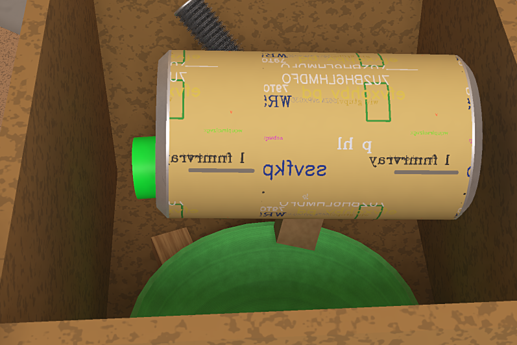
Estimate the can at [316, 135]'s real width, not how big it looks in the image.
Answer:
Around 6.4 cm, I'd say.
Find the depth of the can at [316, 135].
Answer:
38.9 cm from the camera.
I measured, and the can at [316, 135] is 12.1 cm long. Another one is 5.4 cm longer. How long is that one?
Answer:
Going by the figure you gave, it's 17.5 cm.
